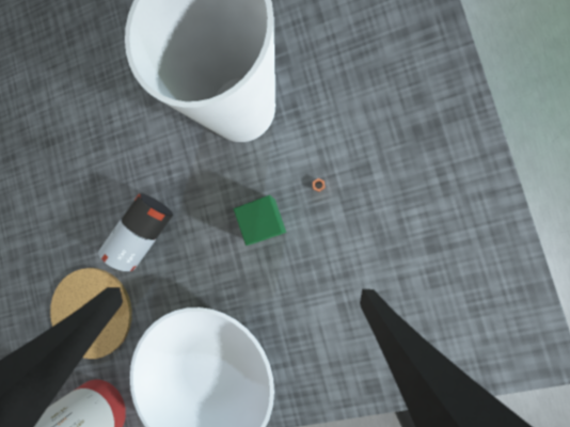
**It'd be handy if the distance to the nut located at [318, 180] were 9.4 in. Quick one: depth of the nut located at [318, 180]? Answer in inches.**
8.8

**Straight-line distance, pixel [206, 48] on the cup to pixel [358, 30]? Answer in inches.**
5

